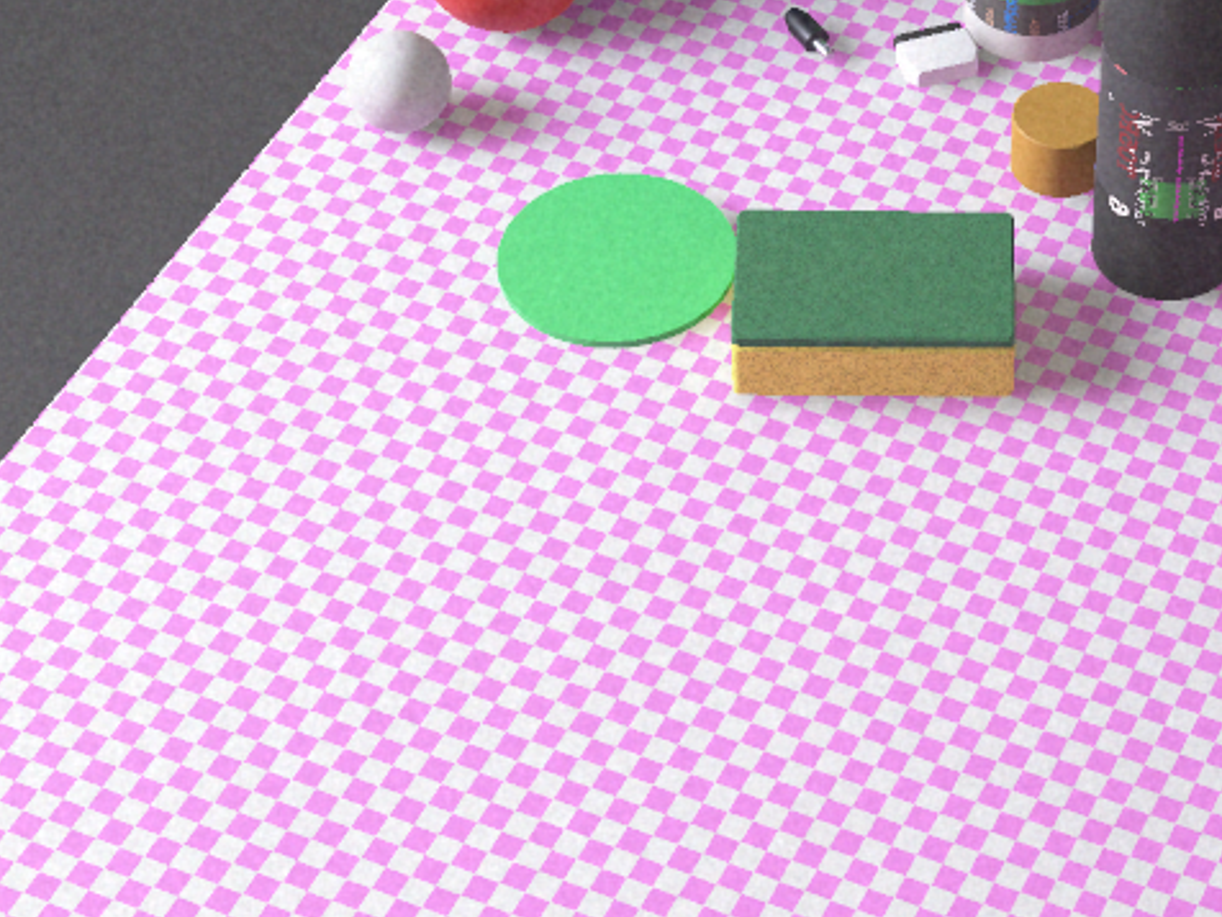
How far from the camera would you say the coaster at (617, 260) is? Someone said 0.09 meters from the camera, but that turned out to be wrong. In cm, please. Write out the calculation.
Physical size ≈ 9.4 cm
Edges: (496, 260), (732, 260)
Apparent size = 732 − 496 = 236 px
Focal length ≈ 3750 px
Distance from the camera = focal length × physical size ÷ apparent size = 3750 × 9.4 ÷ 236 = 149.4 cm
